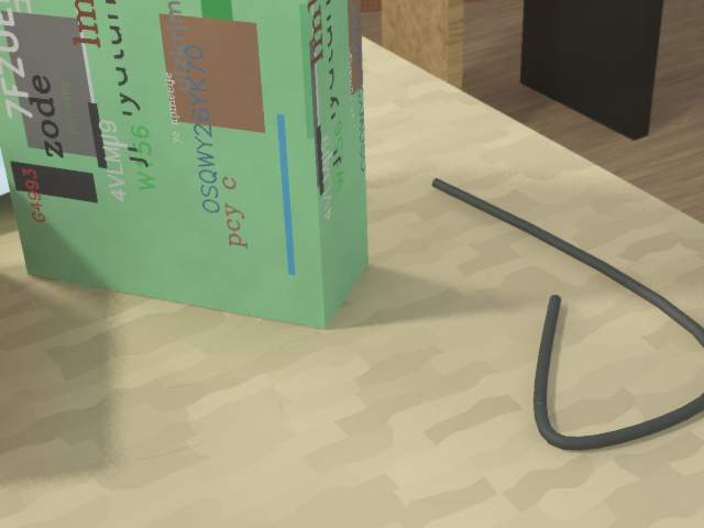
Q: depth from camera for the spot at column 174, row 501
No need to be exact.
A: around 17 in
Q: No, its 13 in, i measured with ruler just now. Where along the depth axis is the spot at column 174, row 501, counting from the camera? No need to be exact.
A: 13 in
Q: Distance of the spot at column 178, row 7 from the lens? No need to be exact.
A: around 14 in
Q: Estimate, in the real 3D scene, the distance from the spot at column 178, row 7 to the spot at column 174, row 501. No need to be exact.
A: around 6 in
